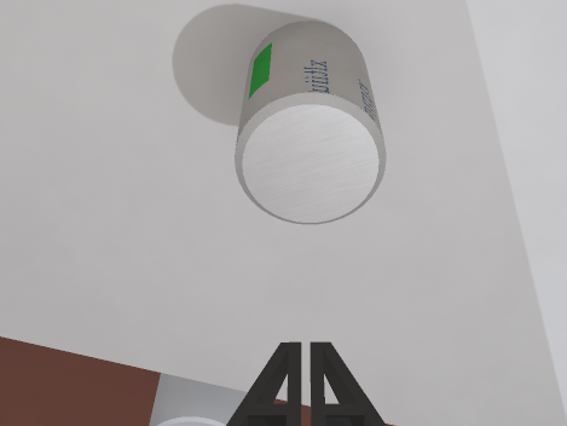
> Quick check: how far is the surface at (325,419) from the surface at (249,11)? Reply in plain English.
Straight-line distance, the surface at (325,419) to the surface at (249,11): 30.9 cm.
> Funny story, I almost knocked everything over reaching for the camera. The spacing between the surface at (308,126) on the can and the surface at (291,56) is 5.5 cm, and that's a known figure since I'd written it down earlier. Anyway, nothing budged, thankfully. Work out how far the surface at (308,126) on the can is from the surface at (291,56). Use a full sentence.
The Euclidean distance from the surface at (308,126) on the can to the surface at (291,56) measures 5.5 cm.
